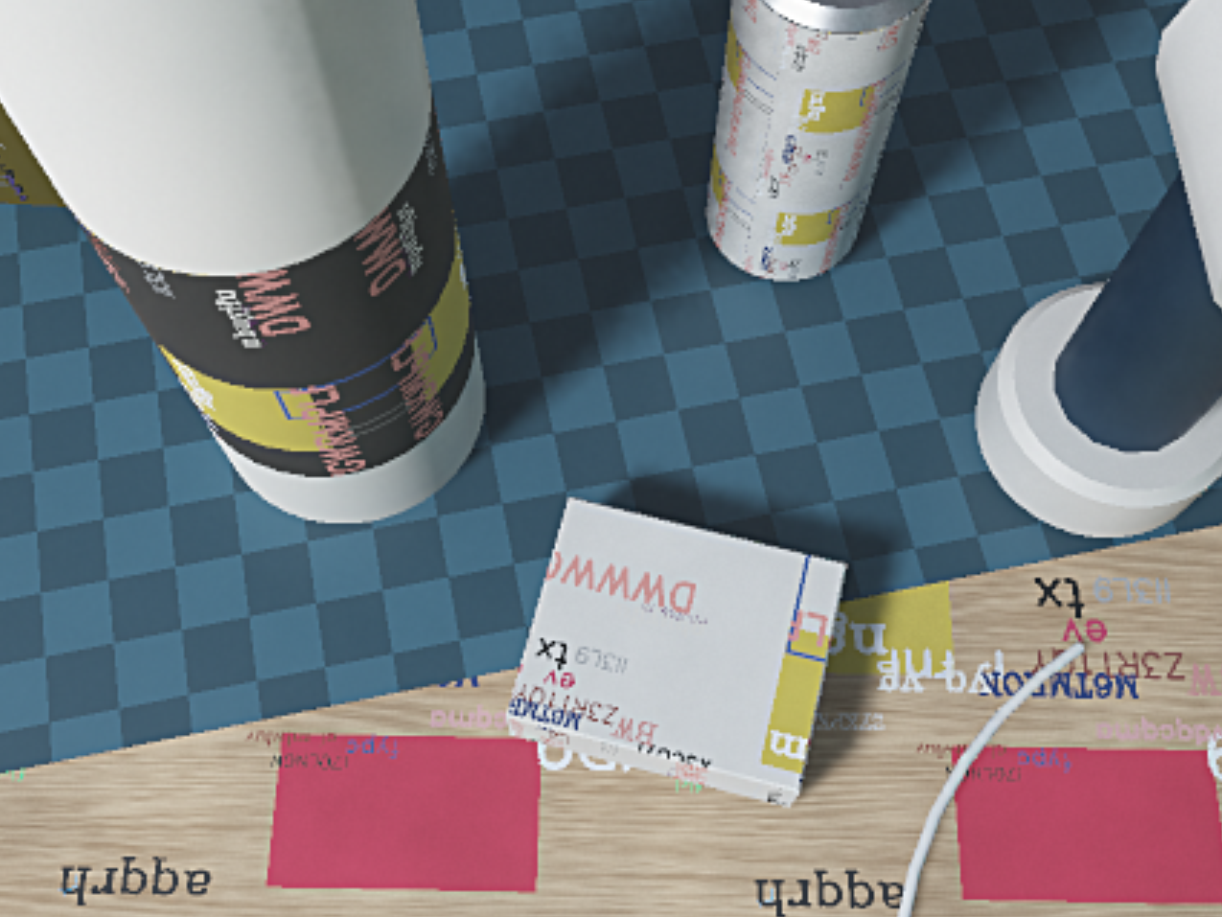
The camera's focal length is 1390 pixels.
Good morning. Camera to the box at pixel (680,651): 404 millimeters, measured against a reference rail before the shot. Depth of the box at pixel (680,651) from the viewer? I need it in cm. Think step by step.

Depth = 40.4 cm (from the question)
No estimate is needed, so the answer is 40.4 cm.
